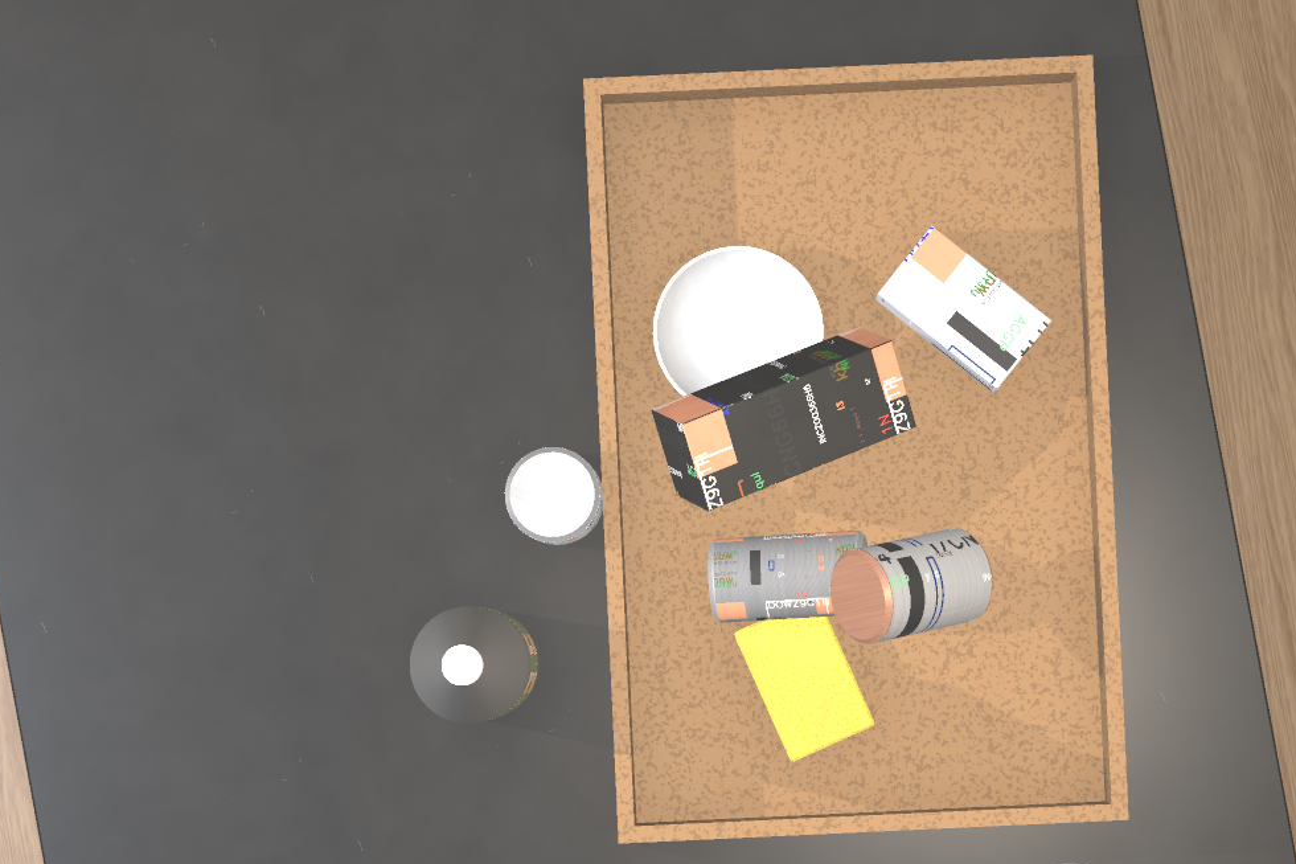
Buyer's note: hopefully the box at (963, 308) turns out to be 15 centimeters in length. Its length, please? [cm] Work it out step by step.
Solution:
Distance ≈ 393.8 cm
Edges: (904, 262), (1022, 356)
Span in pixels = √((1022 - 904)² + (356 - 262)²) = 151 px
Focal length ≈ 5020 px
True span = distance × span in pixels / focal length = 393.8 × 151 / 5020 = 11.8 cm
